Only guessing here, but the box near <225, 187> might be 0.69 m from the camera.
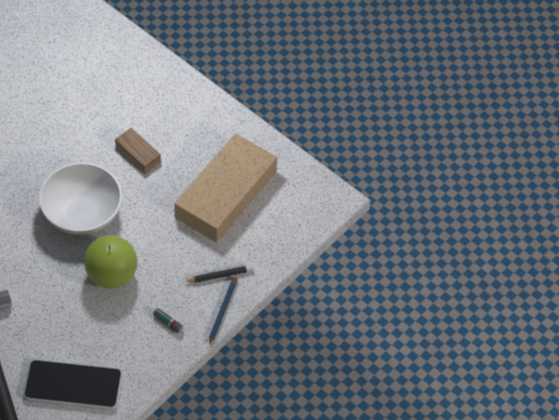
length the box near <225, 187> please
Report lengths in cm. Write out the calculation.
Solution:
Depth ≈ 261.4 cm
Edge pixels: (191, 227), (259, 146)
Span in the image = √((259 - 191)² + (227 - 146)²) = 106 px
Focal length ≈ 1650 px
Real span = depth · span in the image / focal length = 261.4 · 106 / 1650 = 16.8 cm
